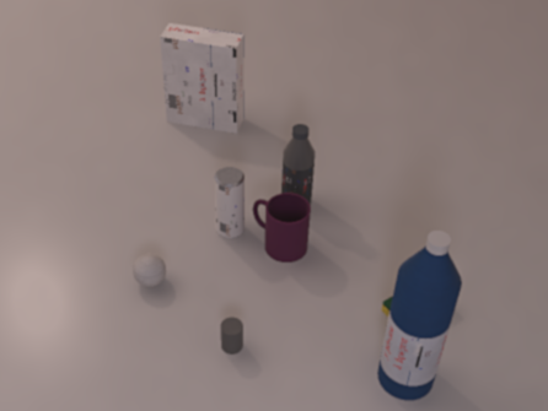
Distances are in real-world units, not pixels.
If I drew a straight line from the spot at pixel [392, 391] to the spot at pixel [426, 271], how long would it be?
26 cm

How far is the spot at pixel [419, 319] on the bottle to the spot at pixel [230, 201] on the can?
44.3 cm

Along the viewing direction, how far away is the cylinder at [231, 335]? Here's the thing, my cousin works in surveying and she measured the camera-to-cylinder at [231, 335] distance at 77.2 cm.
77.2 cm

